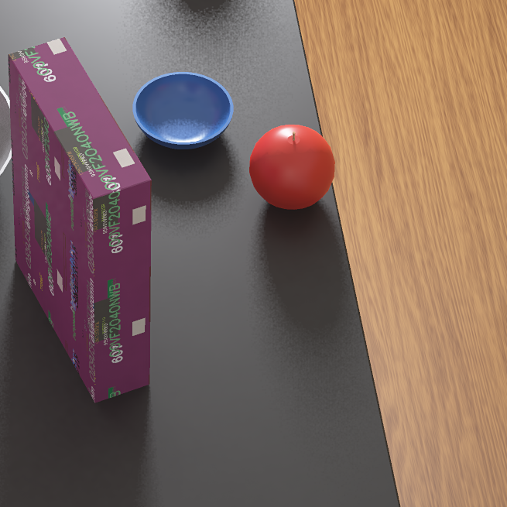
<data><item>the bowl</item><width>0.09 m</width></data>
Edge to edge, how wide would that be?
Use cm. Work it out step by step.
True size ≈ 9.0 cm (from the question)
Answer: 9.0 cm
